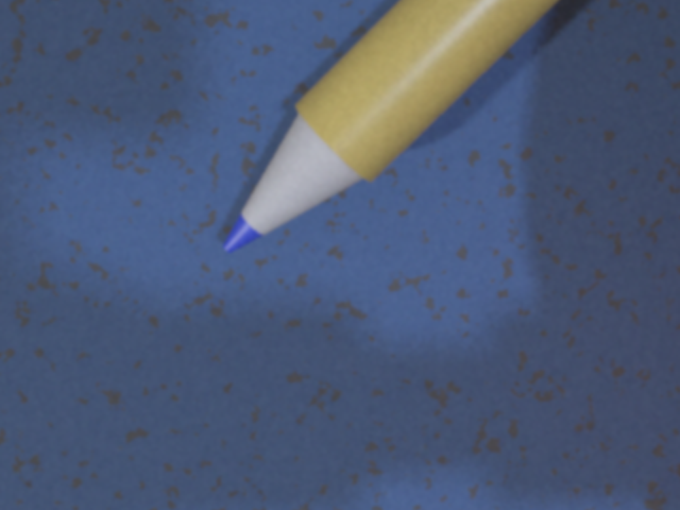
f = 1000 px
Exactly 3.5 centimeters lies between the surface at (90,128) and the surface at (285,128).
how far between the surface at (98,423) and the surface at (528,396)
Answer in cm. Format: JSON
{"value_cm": 8.3}
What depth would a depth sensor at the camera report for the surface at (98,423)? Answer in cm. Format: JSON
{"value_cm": 19.8}
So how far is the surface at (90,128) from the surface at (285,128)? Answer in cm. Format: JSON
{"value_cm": 3.5}
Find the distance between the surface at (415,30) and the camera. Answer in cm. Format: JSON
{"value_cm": 16.2}
